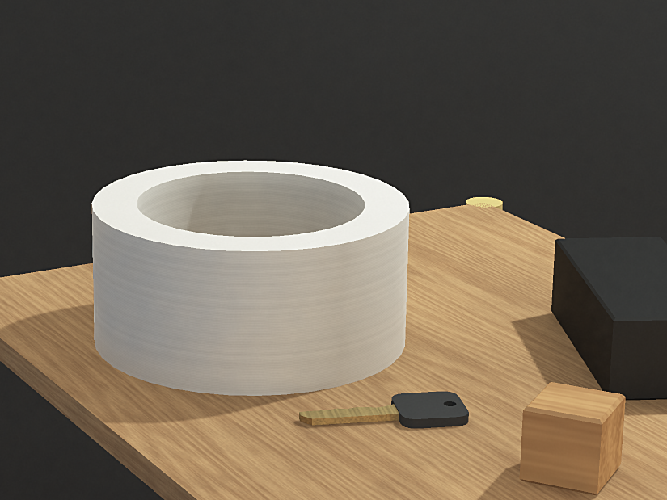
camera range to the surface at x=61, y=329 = 27.9 in
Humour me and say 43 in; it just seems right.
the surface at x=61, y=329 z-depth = 27.9 in
